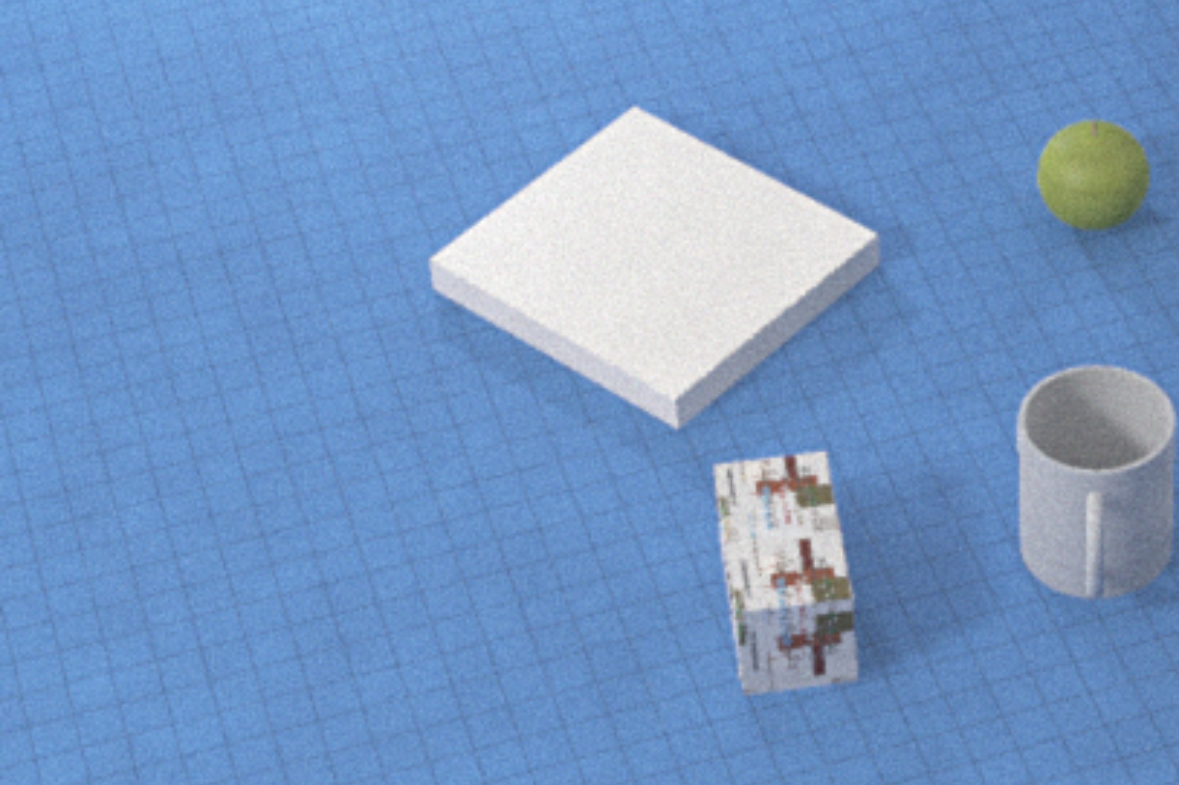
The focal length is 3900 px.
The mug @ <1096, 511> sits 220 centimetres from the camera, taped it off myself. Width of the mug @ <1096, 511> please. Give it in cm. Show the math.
Depth ~ 220.0 cm (as stated)
Edge pixels: (1021, 482), (1171, 482)
Span in pixels = 1171 - 1021 = 150 px
Actual span = depth * span in pixels / focal length = 220.0 * 150 / 3900 = 8.5 cm
